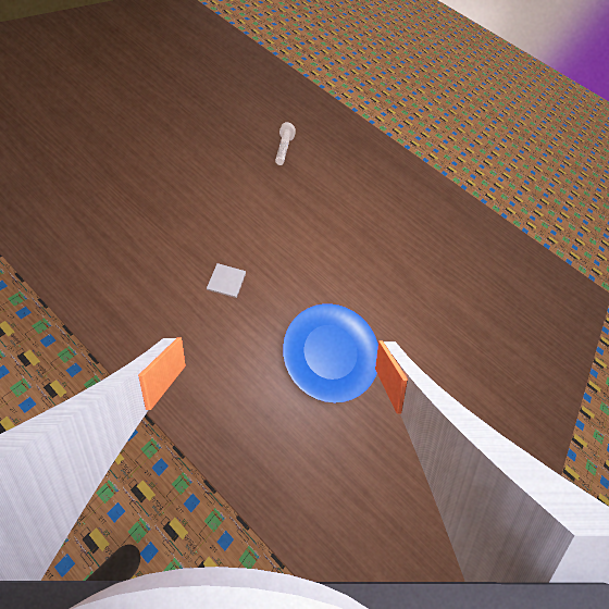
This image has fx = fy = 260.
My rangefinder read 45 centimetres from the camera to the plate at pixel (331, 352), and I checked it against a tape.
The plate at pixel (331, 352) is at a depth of 45 centimetres.
